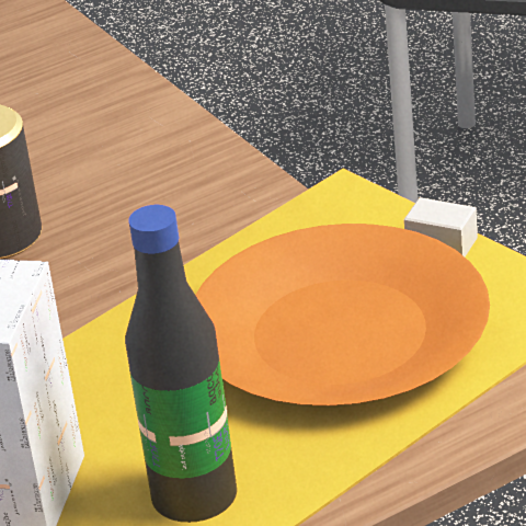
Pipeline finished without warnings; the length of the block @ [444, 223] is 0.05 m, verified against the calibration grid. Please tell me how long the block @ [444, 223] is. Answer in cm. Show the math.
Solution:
Actual size = 5.0 cm (your figure)
No estimate is needed, so the answer is 5.0 cm.
